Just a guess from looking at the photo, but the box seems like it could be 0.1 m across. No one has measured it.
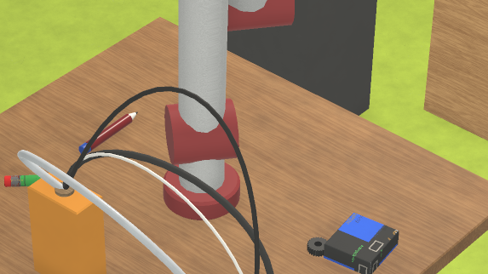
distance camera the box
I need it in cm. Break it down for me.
True size ≈ 8.2 cm
Edges: (334, 233), (388, 255)
Apparent size = √((388 - 334)² + (255 - 233)²) = 58 px
Focal length ≈ 1700 px
Depth = focal length · true size / apparent size = 1700 · 8.2 / 58 = 240.3 cm
